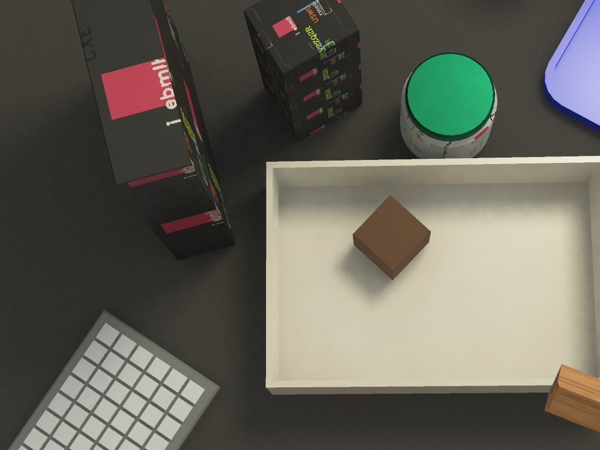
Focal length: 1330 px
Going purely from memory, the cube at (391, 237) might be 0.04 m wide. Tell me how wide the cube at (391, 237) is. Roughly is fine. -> 0.05 m
